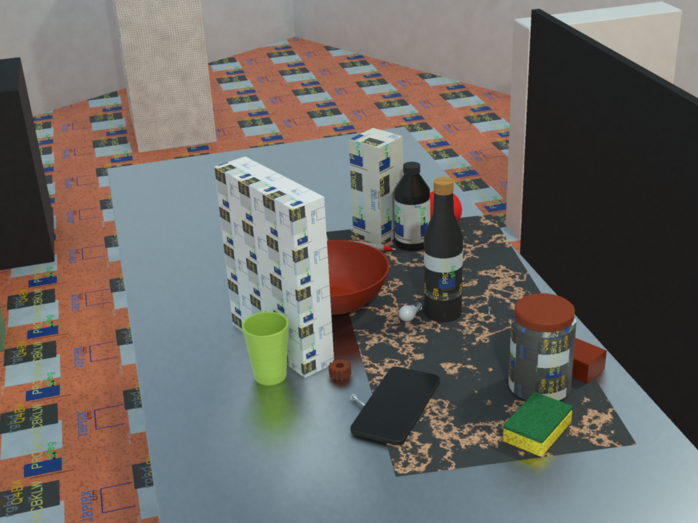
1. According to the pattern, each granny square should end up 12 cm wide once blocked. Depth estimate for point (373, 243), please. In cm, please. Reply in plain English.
The camera is separated from point (373, 243) by 180.5 cm.
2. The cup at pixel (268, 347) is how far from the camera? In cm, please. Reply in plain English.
Seen from the camera, the cup at pixel (268, 347) lies at a depth of 139.4 cm.
